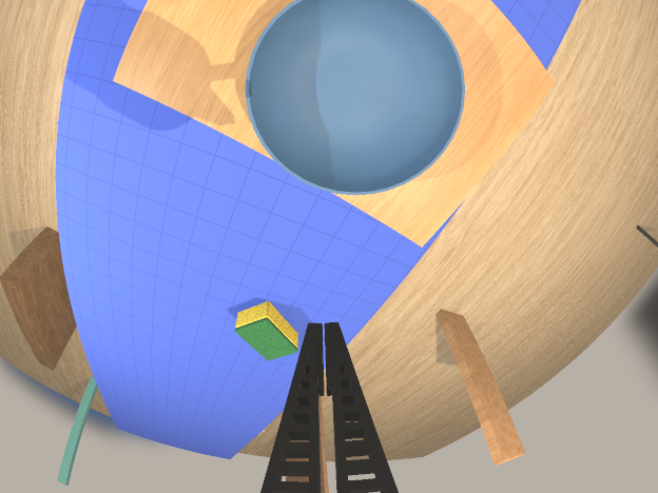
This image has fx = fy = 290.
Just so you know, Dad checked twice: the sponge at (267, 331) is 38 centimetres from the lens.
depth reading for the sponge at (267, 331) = 38 centimetres
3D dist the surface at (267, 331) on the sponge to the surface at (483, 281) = 160.8 centimetres
